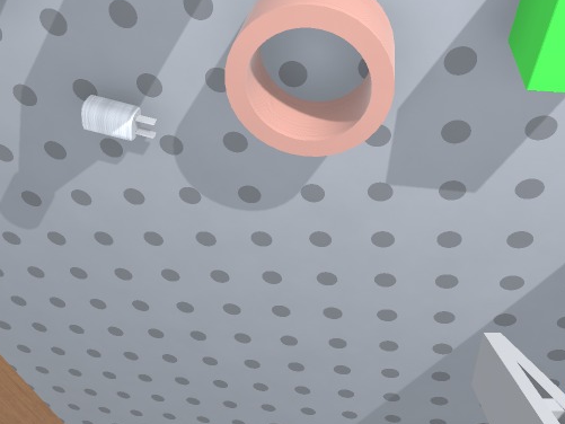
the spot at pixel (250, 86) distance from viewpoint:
0.321m
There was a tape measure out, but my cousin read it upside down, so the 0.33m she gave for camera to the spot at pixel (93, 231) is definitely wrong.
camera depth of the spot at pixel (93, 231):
0.506m
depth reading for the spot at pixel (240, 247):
0.486m
